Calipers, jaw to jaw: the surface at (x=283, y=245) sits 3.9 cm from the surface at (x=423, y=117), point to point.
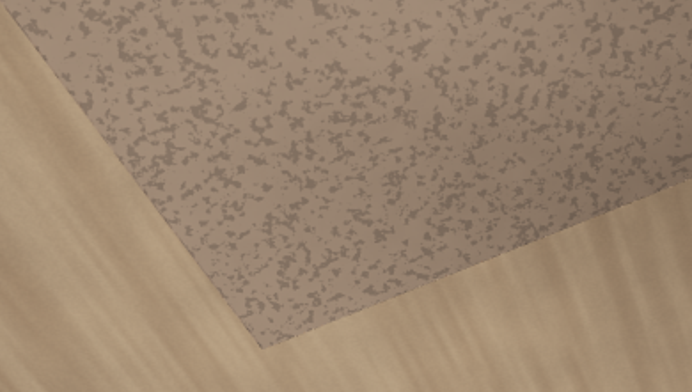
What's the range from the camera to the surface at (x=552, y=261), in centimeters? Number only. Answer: 24.5
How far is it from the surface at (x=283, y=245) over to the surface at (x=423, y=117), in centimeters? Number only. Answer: 3.9
